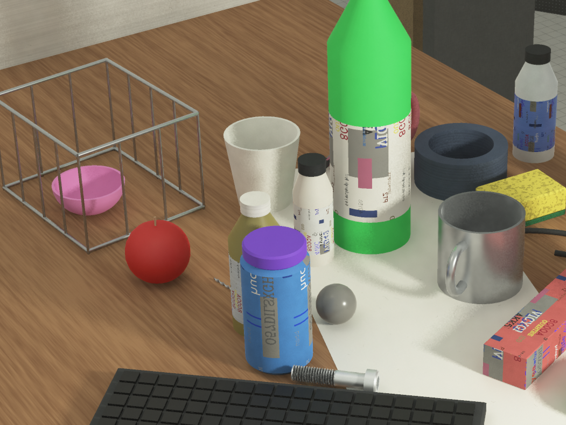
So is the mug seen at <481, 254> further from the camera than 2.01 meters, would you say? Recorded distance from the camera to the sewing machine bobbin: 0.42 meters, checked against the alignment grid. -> no
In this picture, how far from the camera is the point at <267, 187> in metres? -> 1.84
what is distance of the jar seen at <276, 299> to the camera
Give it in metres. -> 1.53
